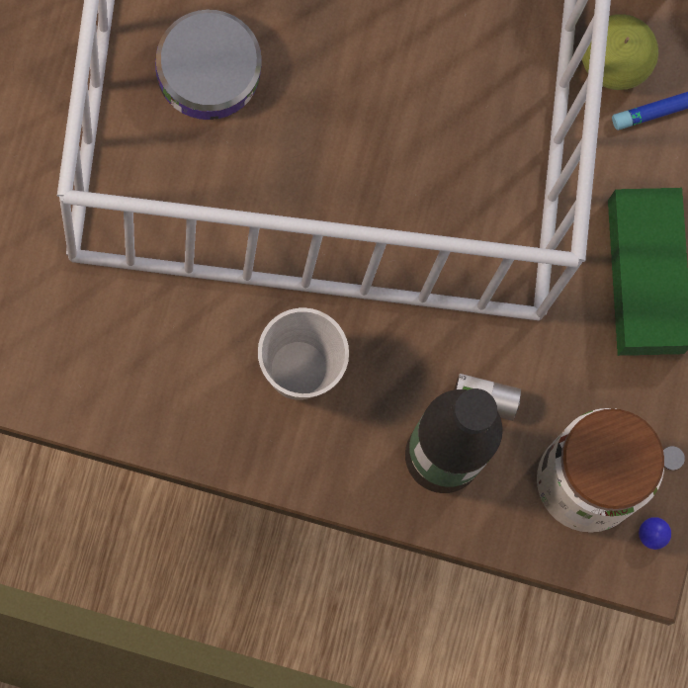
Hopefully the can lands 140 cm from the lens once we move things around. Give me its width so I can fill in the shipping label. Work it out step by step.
Depth ≈ 221.2 cm
Edge pixels: (156, 64), (260, 64)
Apparent span = 260 - 156 = 104 px
Focal length ≈ 2760 px
True span = depth · apparent span / focal length = 221.2 · 104 / 2760 = 8.3 cm
